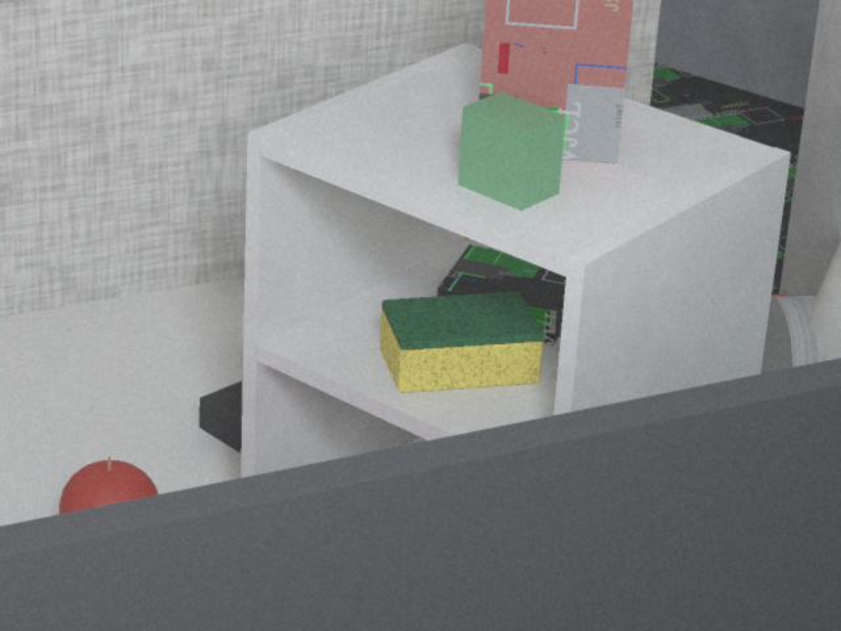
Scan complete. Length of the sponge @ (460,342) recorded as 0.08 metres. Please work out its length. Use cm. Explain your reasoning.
Actual span = 8.0 cm (your figure)
Answer: 8.0 cm
